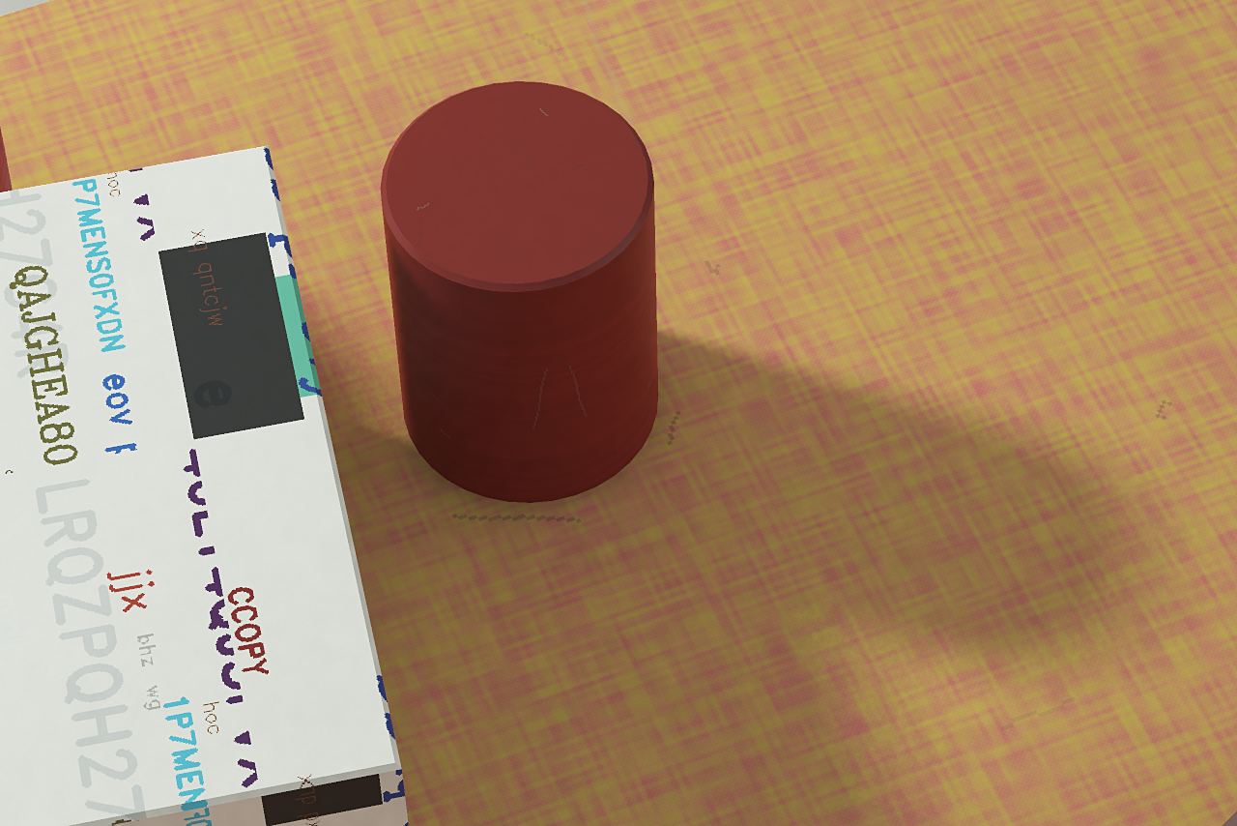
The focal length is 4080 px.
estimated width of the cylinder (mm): 44
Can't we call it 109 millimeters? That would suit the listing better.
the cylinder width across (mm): 44
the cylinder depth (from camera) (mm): 664
